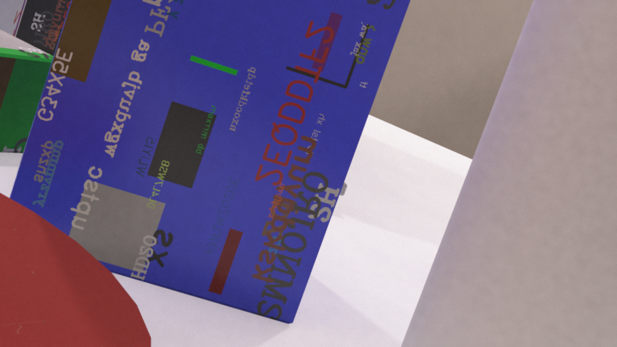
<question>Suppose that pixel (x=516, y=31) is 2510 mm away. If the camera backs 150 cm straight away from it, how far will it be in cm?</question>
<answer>401</answer>
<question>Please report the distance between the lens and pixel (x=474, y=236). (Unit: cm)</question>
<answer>21.2</answer>
